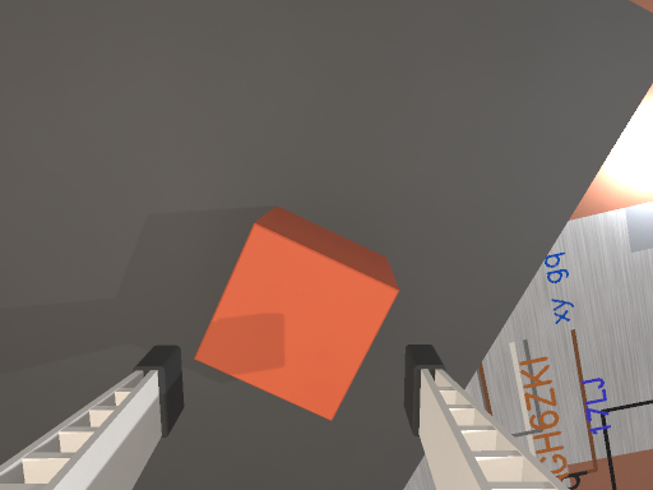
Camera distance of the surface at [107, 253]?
Relative to the camera, the surface at [107, 253] sits at a depth of 25.9 centimeters.
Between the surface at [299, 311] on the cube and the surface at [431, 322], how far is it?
The distance from the surface at [299, 311] on the cube to the surface at [431, 322] is 9.4 centimeters.
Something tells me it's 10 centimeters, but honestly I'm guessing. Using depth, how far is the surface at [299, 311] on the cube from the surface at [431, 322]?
A straight line from the surface at [299, 311] on the cube to the surface at [431, 322] would be 9.4 centimeters long.
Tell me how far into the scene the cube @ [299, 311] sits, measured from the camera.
The camera sees the cube @ [299, 311] at a depth of 19.4 centimeters.
